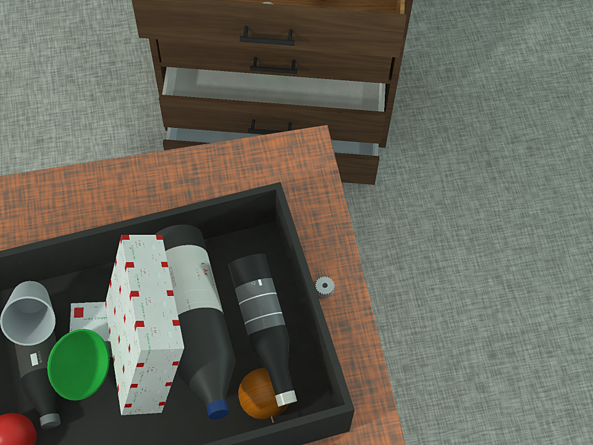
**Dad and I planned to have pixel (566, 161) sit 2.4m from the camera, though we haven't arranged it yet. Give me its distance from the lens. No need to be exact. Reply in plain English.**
The depth of pixel (566, 161) is 2.7m.

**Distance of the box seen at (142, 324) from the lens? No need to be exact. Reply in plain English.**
Seen from the camera, the box seen at (142, 324) lies at a depth of 1.4m.

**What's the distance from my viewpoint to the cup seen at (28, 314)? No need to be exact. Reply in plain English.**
The range from the camera to the cup seen at (28, 314) is 1.6m.

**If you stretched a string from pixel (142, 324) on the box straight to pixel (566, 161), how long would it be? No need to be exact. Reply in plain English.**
The straight-line distance between pixel (142, 324) on the box and pixel (566, 161) is 1.6m.

